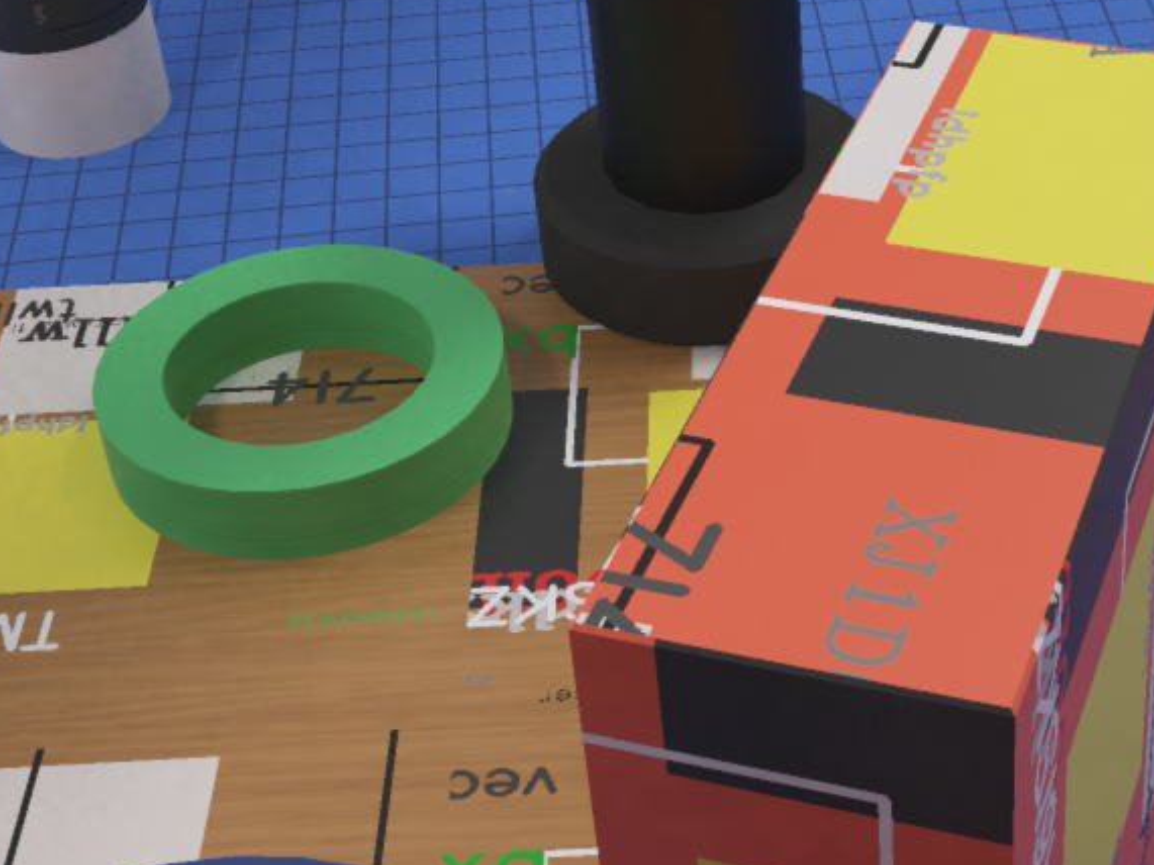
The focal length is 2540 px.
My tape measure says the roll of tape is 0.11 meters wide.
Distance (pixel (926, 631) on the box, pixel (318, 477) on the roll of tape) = 0.364 meters
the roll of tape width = 0.11 meters
